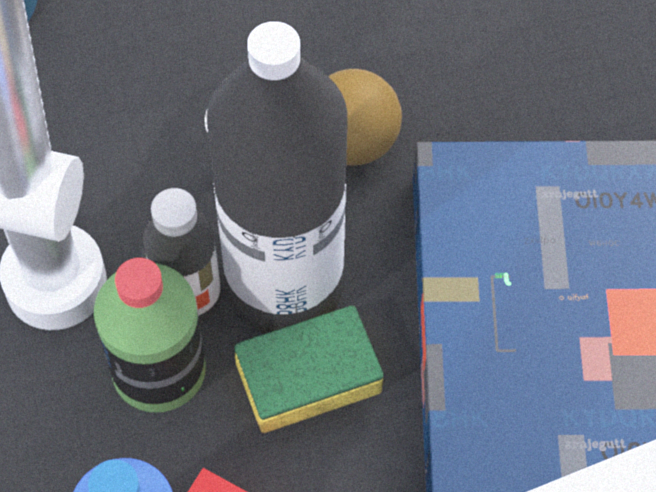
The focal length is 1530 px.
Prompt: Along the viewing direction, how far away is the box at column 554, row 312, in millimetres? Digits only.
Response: 1078

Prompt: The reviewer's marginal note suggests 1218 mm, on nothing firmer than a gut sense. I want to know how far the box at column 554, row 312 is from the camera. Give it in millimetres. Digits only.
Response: 1078

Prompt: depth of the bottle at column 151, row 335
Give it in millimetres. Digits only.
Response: 1007

